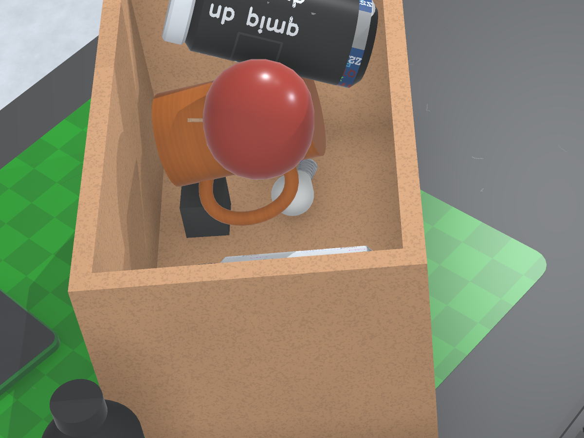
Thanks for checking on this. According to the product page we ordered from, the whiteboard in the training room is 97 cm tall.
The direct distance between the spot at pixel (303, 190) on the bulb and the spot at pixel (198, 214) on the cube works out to 8 cm.
